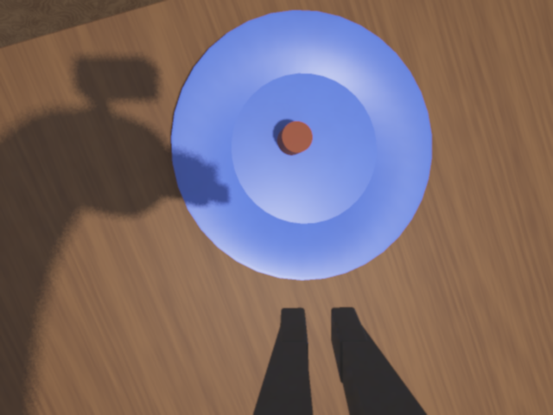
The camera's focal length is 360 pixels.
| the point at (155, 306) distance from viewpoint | 360 millimetres |
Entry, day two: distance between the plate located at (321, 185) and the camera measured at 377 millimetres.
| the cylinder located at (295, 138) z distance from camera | 340 millimetres |
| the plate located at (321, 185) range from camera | 377 millimetres |
